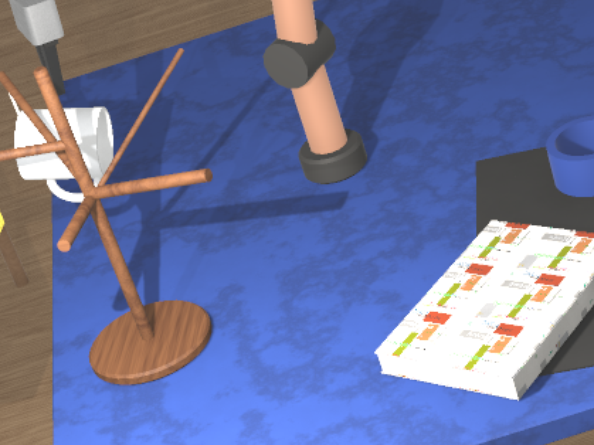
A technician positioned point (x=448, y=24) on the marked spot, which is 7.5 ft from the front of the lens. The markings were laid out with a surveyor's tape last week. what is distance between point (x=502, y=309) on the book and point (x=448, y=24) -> Straight line: 2.3 ft.
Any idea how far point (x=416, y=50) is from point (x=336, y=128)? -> It comes to 0.9 ft.
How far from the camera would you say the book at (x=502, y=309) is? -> The camera is 5.5 ft from the book at (x=502, y=309).
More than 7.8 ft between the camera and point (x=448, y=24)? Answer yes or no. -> no
